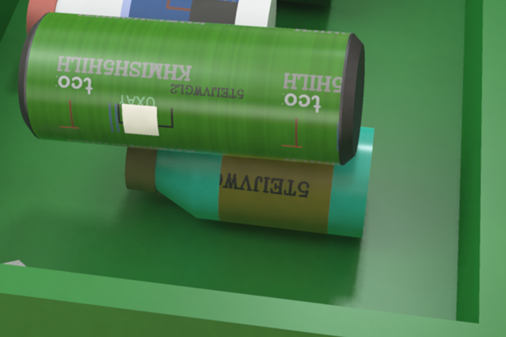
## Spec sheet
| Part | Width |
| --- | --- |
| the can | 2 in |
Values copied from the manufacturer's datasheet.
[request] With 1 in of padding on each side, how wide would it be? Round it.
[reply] 4 in
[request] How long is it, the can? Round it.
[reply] 5 in
